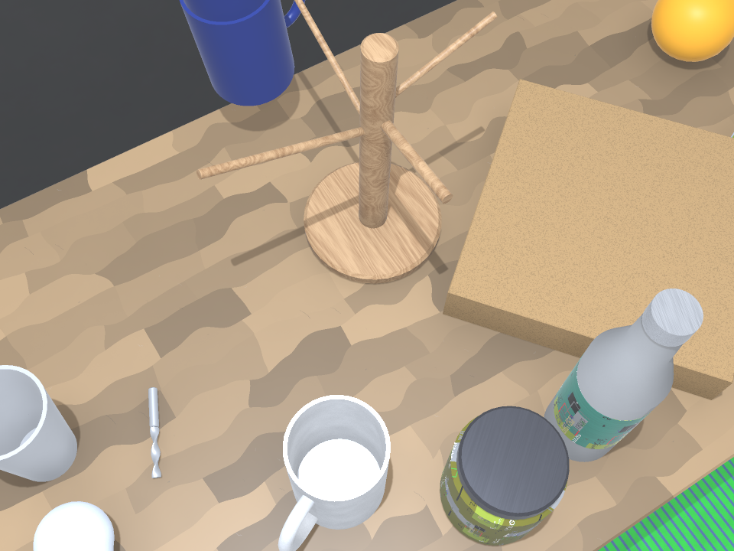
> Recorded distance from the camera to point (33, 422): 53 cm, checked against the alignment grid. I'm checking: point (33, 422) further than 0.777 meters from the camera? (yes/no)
No.
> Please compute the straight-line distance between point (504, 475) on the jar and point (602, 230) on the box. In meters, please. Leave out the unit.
0.207
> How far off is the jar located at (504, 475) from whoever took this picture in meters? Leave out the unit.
0.444
